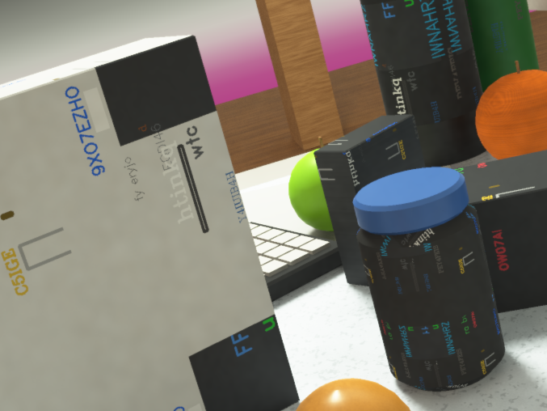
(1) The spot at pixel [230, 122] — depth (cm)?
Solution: 465.7 centimetres
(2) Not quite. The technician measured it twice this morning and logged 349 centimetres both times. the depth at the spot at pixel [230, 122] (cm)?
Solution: 349 centimetres
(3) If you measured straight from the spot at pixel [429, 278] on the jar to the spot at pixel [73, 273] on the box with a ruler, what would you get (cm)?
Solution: 12.4 centimetres
